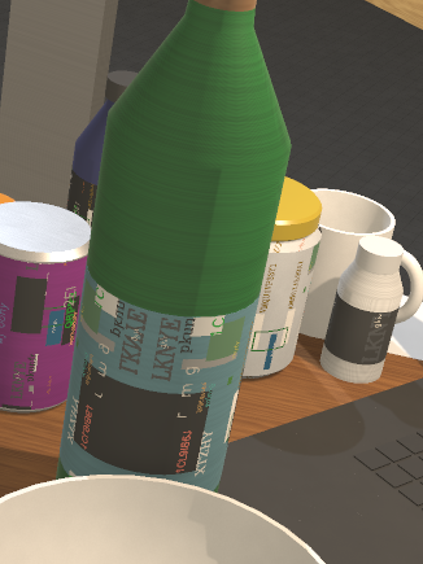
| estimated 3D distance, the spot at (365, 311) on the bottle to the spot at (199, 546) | 27 centimetres |
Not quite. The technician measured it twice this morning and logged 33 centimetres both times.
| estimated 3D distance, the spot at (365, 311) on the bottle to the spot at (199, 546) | 33 centimetres |
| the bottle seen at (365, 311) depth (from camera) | 110 centimetres |
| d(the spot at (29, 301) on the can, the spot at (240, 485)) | 20 centimetres |
